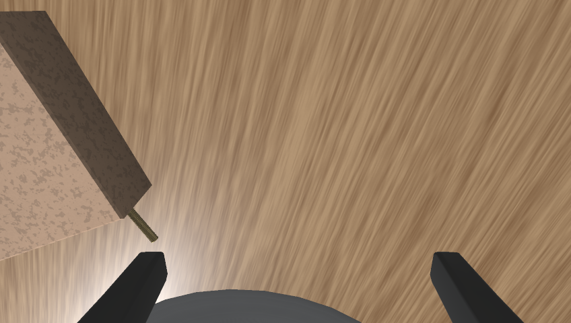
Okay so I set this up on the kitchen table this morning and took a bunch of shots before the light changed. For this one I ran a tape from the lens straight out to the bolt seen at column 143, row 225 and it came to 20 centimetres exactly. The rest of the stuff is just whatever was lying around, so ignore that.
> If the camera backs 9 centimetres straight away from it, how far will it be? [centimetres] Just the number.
29
